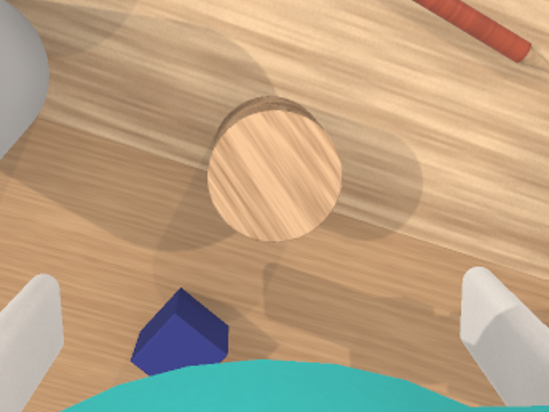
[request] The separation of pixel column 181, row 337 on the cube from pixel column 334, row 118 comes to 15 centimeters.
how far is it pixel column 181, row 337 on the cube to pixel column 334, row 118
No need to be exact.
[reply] 15 centimeters
